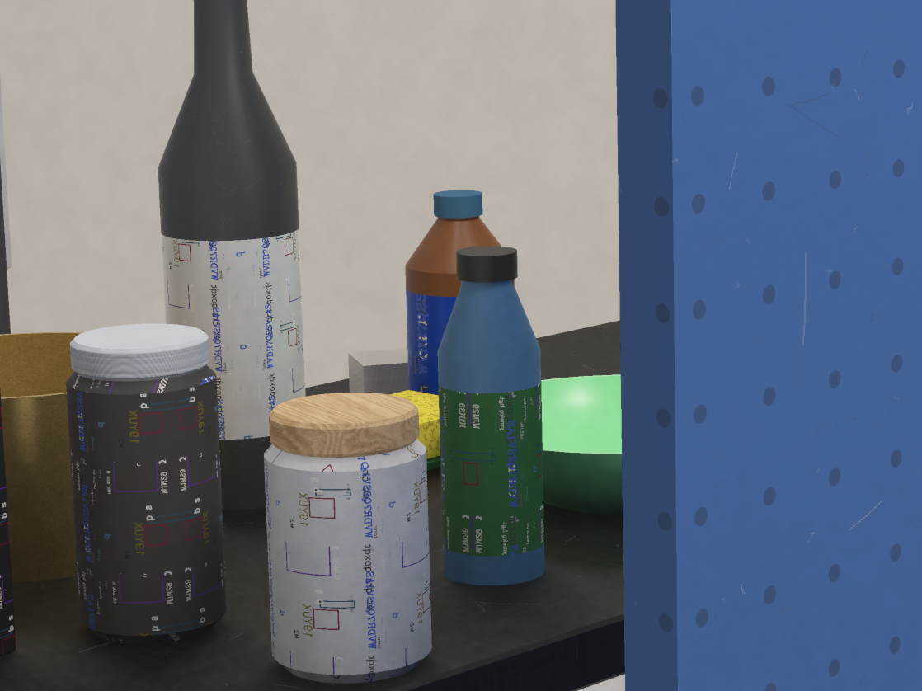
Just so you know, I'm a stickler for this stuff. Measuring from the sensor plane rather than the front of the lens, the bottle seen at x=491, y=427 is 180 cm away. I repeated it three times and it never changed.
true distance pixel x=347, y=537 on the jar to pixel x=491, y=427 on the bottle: 22.7 cm
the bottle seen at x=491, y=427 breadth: 7 cm
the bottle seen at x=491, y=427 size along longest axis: 23.3 cm
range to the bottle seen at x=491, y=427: 180 cm
